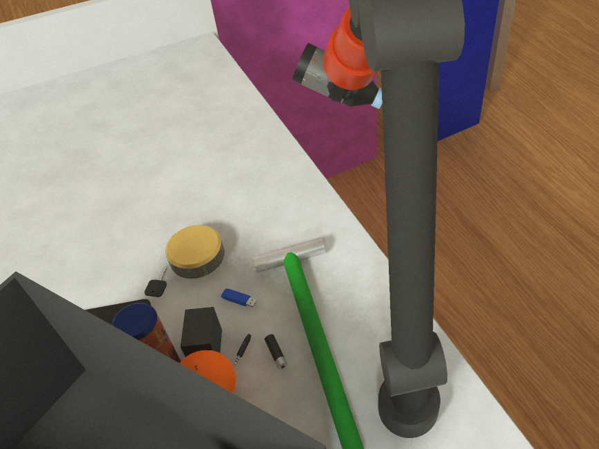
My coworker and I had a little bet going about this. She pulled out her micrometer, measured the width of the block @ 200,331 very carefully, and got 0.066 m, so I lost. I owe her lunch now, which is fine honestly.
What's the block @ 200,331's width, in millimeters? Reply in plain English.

According to the information above, 66 millimetres.

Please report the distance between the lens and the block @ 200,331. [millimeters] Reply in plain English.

957 millimetres from the camera.

